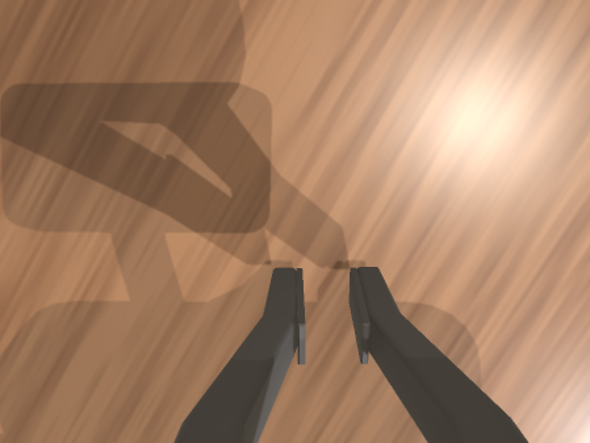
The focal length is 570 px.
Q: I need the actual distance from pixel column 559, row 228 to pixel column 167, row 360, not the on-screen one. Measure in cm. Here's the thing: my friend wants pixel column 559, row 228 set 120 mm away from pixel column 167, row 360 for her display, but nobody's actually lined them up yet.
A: 12.6 cm
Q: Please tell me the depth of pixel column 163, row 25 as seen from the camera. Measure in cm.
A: 16.7 cm
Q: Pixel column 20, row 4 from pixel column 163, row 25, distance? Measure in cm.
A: 4.3 cm
